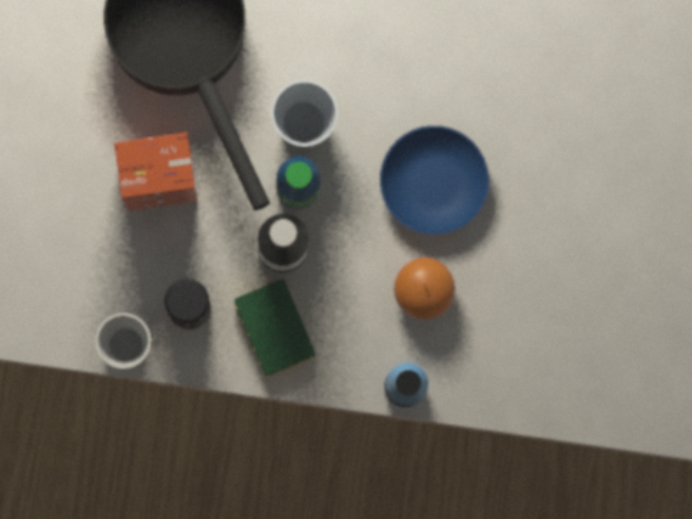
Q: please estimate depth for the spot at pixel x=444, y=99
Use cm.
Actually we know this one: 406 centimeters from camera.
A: 406 centimeters
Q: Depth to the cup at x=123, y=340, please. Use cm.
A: 403 centimeters
